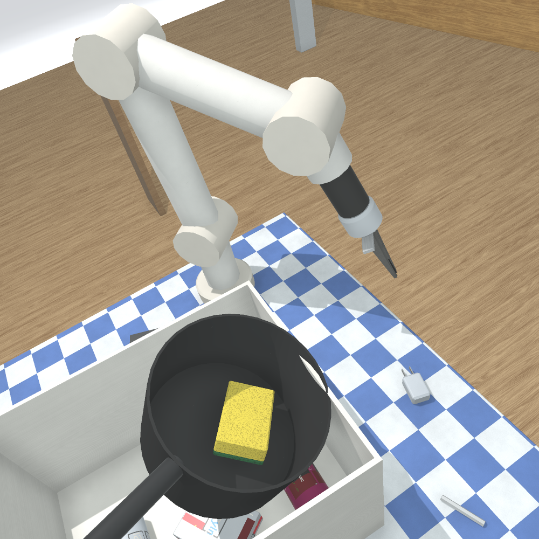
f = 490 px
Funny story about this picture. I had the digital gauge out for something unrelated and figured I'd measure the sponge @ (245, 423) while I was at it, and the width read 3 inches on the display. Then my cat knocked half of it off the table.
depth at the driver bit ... 33 inches.
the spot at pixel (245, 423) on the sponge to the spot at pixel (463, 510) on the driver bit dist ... 16 inches.
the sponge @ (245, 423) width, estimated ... 3 inches.
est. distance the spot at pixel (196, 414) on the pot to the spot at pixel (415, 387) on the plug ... 18 inches.
